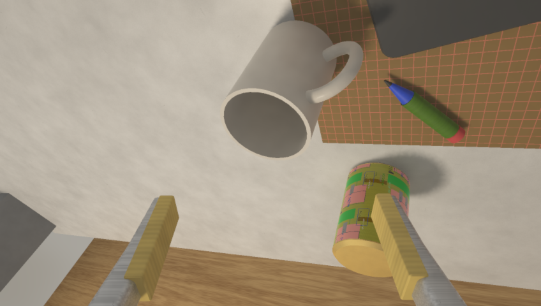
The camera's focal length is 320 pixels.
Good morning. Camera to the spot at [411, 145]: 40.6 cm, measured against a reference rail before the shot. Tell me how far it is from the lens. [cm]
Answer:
The stated value is 40.6 cm.
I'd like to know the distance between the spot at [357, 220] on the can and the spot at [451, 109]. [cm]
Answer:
Straight line: 16.6 cm.
